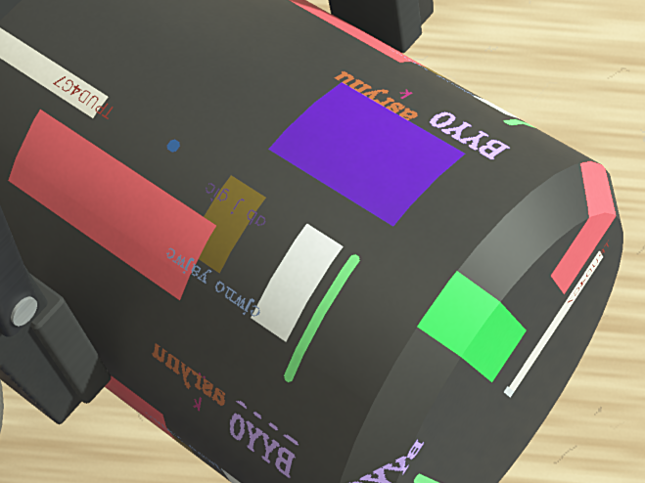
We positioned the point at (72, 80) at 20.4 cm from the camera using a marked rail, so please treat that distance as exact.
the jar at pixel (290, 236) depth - 18.7 cm.
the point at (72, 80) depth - 20.4 cm.
